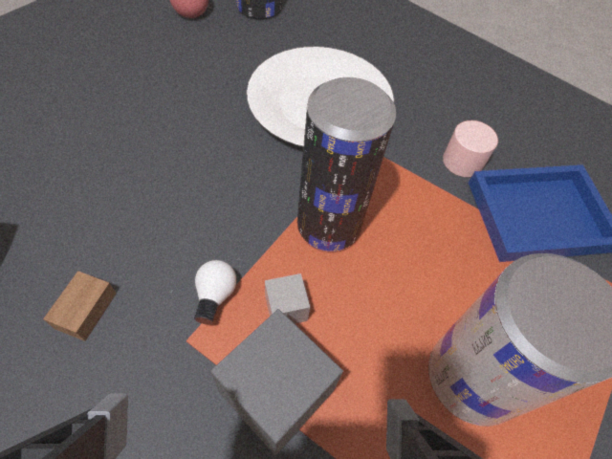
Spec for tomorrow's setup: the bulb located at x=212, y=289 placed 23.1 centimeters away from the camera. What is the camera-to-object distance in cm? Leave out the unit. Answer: 31.8
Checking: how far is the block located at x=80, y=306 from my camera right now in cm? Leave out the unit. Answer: 31.5
